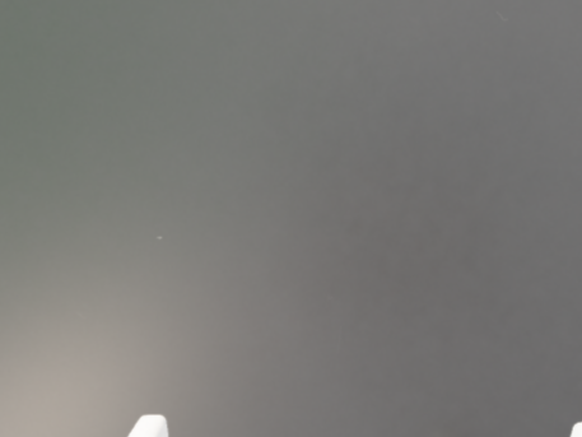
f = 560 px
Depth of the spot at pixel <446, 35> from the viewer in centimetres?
The depth at the spot at pixel <446, 35> is 19 centimetres.
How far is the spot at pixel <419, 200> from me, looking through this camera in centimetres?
The camera is separated from the spot at pixel <419, 200> by 21 centimetres.
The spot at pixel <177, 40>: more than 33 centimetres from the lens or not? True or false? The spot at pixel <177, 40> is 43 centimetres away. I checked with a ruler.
true
